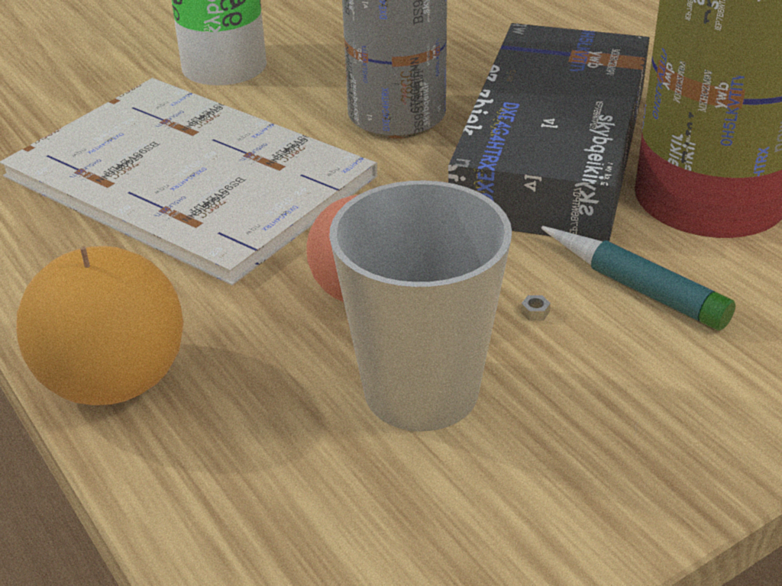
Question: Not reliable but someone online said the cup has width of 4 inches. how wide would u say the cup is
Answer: About 2.7 inches.

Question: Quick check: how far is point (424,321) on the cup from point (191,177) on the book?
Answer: About 10.2 inches.

